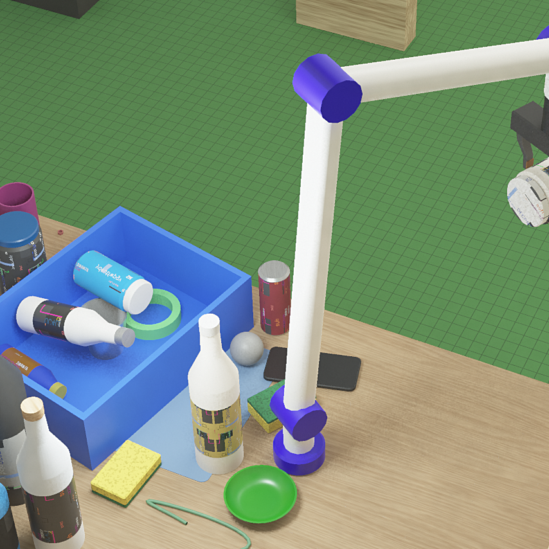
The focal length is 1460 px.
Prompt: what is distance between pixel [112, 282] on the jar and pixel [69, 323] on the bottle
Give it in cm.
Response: 11 cm.

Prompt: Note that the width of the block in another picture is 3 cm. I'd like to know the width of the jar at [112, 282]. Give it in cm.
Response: 6 cm.

